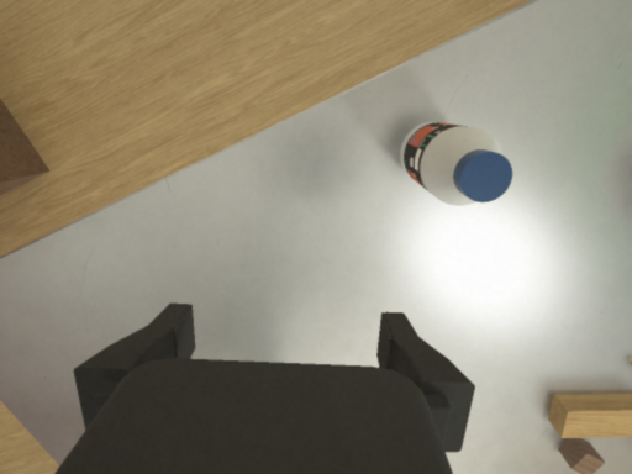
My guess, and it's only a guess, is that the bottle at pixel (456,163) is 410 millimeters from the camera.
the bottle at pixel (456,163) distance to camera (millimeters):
234
